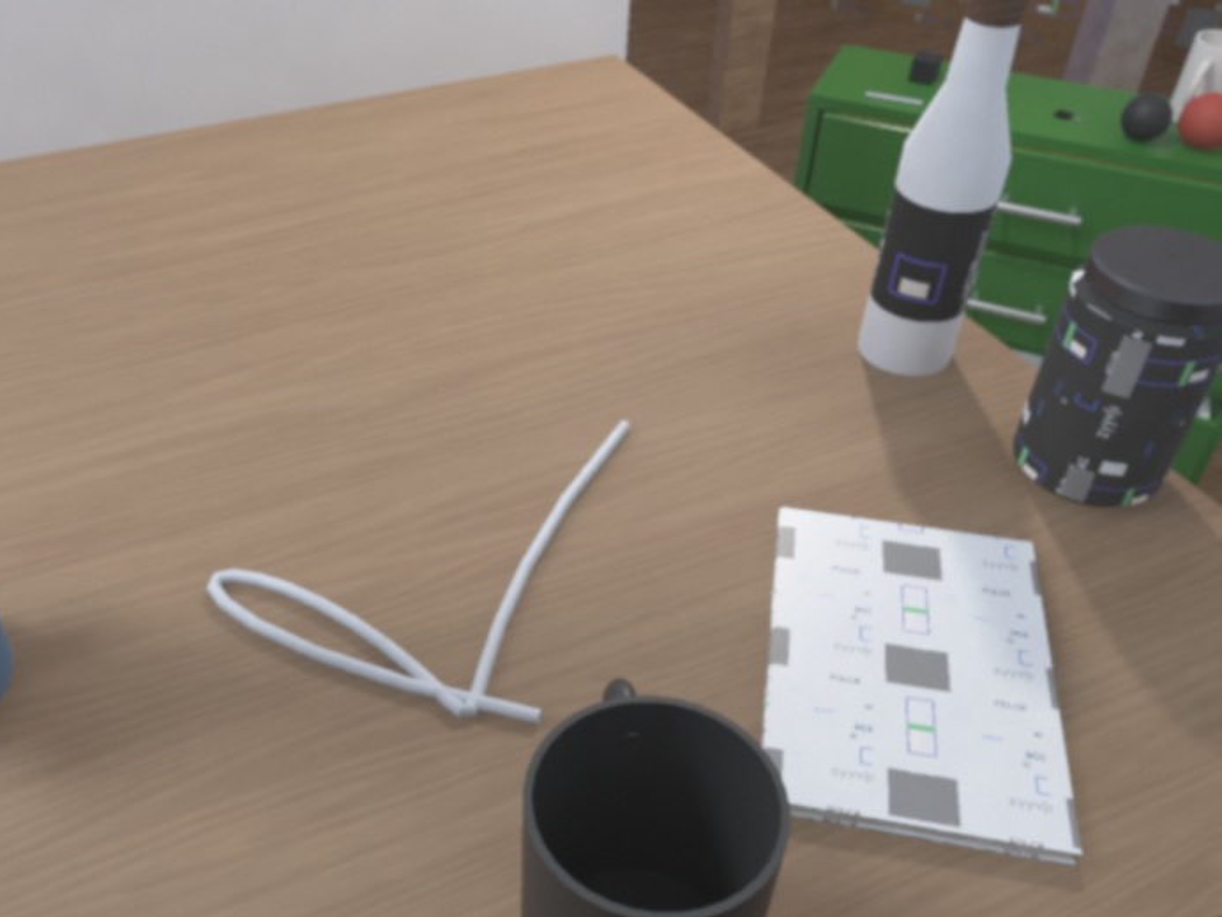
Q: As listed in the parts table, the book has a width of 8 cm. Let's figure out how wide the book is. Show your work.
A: True span = 8.0 cm (as stated)
There's nothing to calculate: the width is 8.0 cm.
